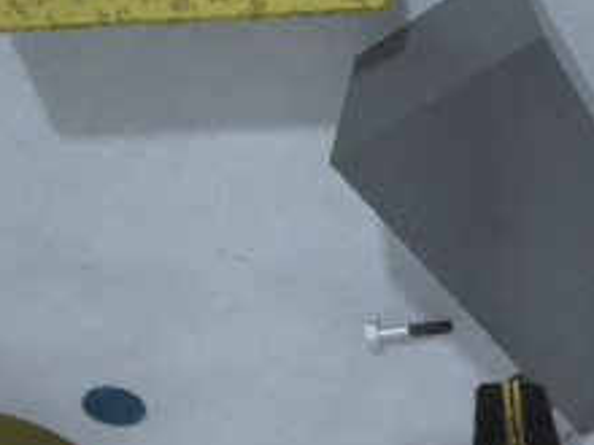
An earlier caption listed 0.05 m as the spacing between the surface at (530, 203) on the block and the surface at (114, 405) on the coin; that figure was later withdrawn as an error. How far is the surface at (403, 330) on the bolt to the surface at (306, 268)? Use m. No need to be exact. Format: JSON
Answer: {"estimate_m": 0.04}
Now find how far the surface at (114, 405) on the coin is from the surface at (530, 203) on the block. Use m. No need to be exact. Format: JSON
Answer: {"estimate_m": 0.19}
